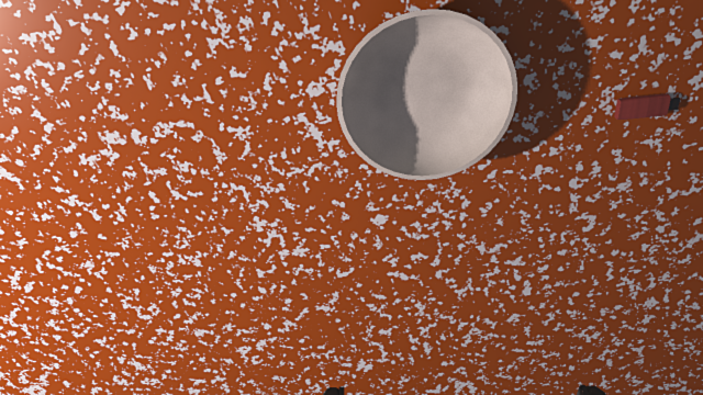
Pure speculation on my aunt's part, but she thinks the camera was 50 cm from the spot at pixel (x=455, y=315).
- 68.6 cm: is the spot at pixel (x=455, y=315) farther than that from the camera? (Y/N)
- N.
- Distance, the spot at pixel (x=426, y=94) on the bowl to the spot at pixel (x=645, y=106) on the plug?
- 14 cm.
